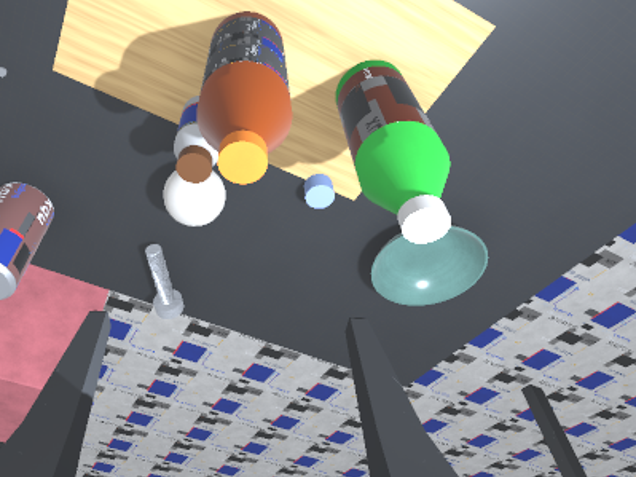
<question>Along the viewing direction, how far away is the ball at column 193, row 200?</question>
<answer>17.4 inches.</answer>
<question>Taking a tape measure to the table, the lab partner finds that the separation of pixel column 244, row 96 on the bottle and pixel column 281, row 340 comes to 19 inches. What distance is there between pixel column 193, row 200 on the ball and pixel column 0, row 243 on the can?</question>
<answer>I get 7.5 inches.</answer>
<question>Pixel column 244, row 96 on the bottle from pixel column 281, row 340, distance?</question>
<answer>I get 19 inches.</answer>
